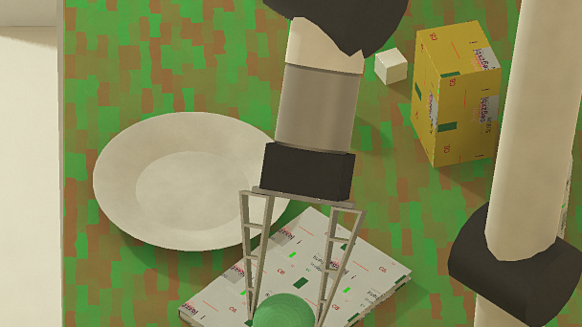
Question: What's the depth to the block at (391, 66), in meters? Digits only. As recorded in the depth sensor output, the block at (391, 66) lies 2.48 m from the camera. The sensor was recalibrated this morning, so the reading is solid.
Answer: 2.48

